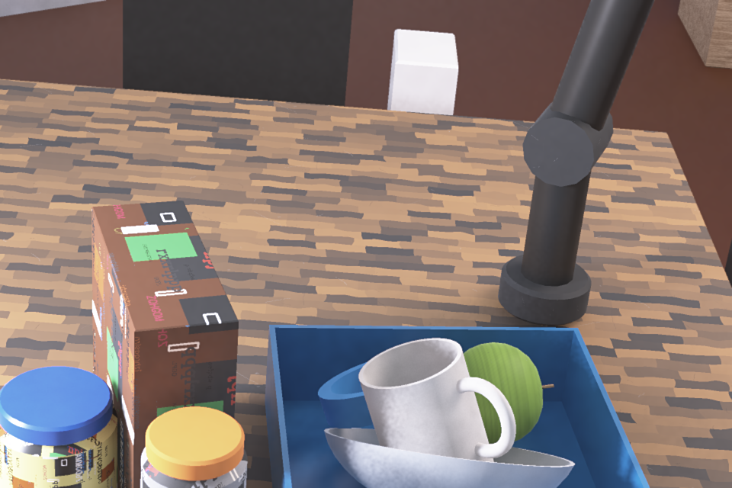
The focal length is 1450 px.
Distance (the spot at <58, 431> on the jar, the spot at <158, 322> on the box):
10.2 cm
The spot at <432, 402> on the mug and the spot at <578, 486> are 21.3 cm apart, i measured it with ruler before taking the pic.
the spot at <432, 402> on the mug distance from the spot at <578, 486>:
21.3 cm
